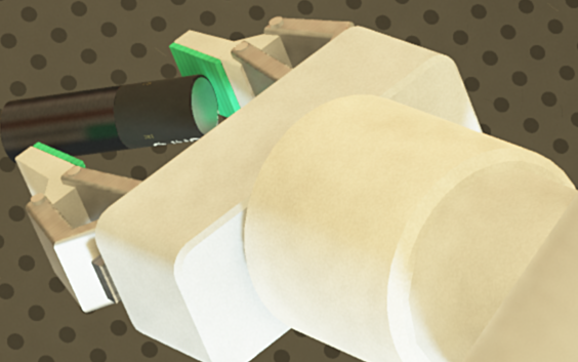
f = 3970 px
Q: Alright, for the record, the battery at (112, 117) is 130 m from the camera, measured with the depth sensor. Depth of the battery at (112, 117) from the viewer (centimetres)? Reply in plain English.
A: 130 m can't be right. It looks like about 127.6 cm.
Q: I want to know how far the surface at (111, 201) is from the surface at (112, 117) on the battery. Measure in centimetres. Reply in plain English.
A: My estimate is 5.7 cm.
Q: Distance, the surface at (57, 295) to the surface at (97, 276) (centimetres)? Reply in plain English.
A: Approximately 129.7 cm.
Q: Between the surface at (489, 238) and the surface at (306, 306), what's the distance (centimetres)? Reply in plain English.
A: Close to 7.8 cm.
